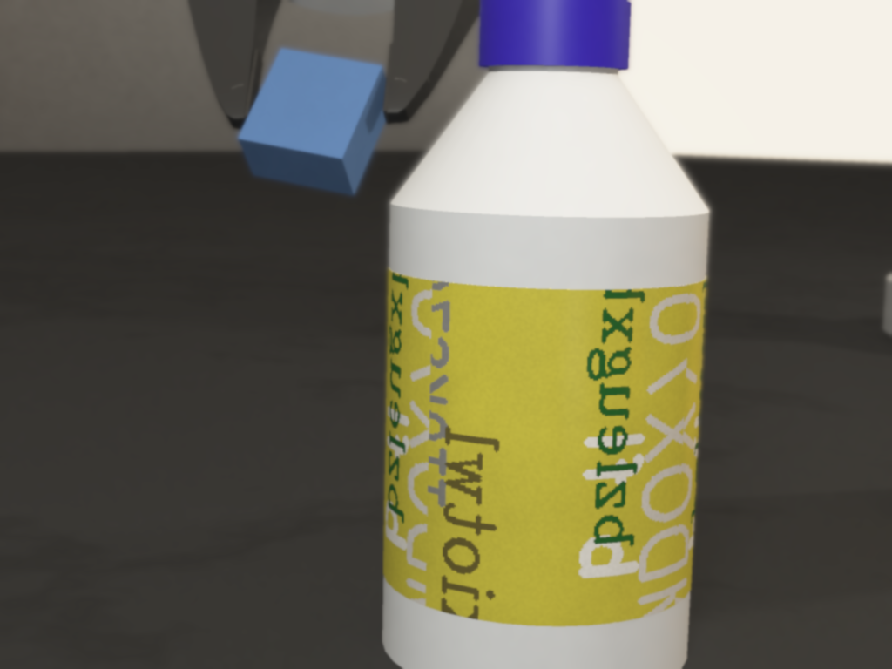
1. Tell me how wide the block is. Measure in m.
0.036
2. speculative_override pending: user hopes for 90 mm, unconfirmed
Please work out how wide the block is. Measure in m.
0.036
